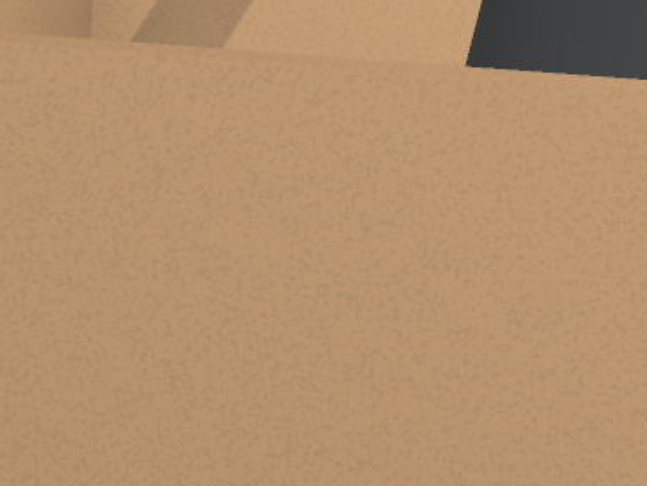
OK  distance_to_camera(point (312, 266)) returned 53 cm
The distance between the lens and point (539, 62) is 60.9 cm.
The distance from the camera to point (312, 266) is 53 cm.
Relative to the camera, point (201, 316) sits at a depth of 53.3 cm.
